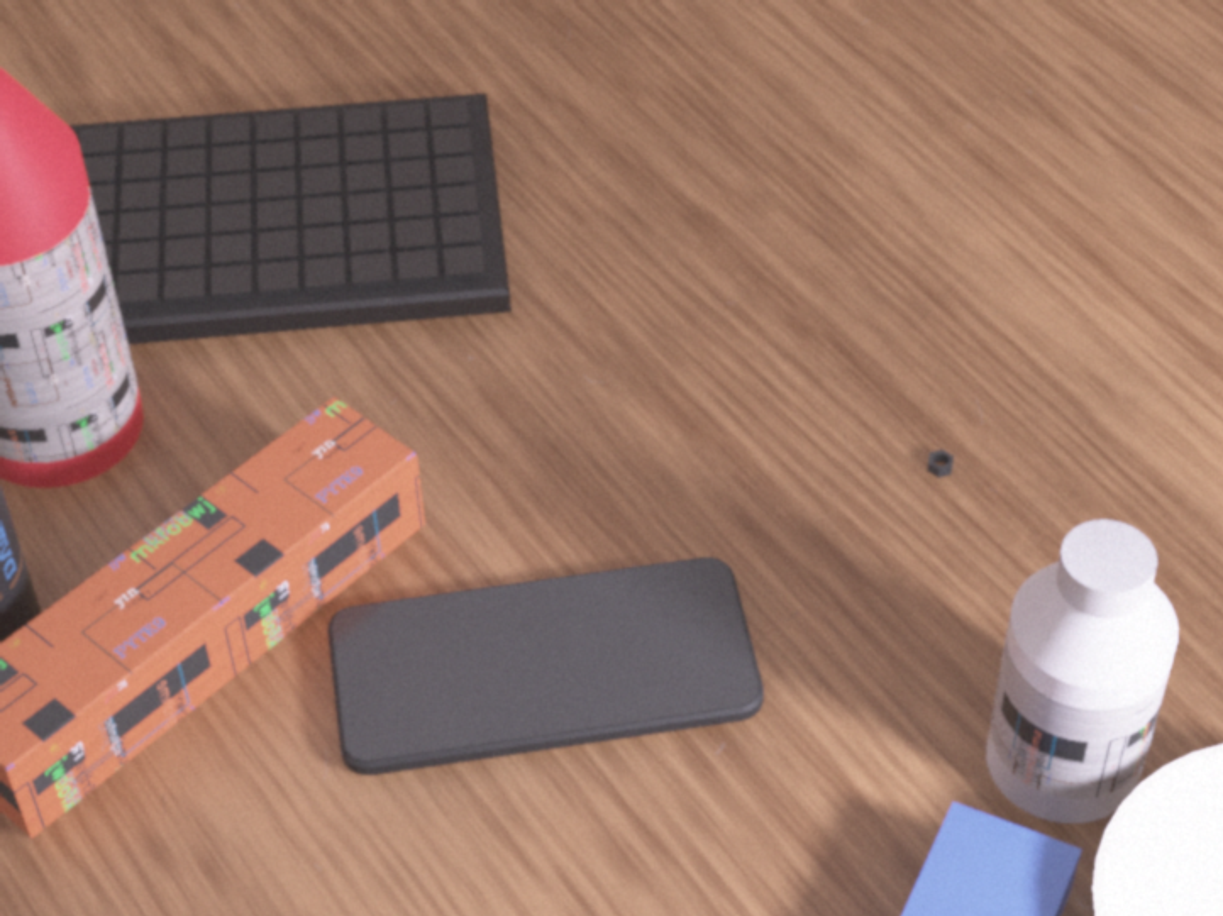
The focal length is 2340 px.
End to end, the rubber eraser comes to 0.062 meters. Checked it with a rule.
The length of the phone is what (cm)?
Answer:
15 cm.
